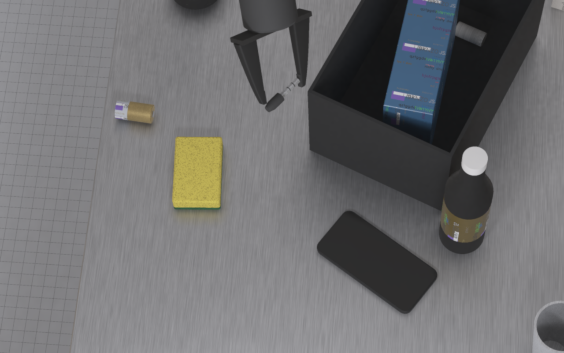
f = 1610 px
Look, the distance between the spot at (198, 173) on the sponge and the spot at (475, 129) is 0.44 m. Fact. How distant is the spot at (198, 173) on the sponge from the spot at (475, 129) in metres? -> 0.44 m
